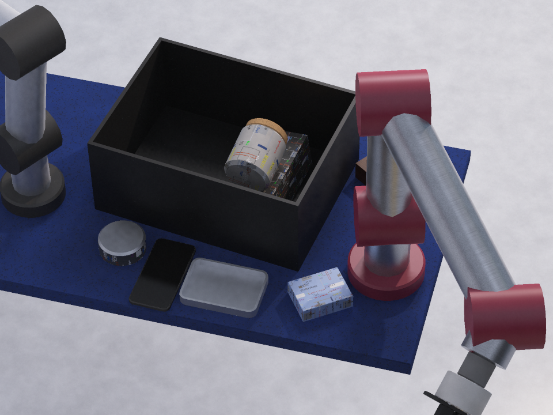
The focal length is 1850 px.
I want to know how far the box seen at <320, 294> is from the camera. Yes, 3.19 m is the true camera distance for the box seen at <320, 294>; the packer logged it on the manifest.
3.19 m.
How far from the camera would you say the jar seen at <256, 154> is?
The depth is 3.23 m.
